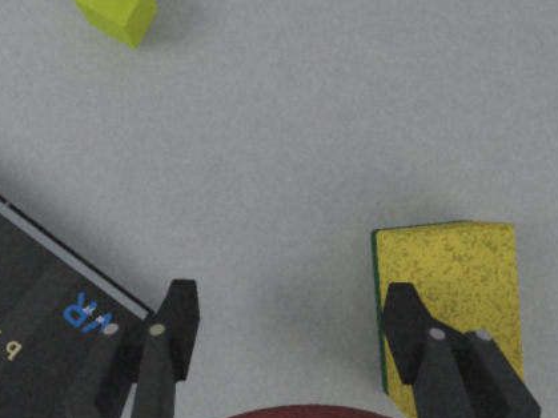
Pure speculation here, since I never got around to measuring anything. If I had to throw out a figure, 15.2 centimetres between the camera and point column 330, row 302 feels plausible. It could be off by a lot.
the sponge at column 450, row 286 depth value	16.6 centimetres
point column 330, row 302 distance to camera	19 centimetres
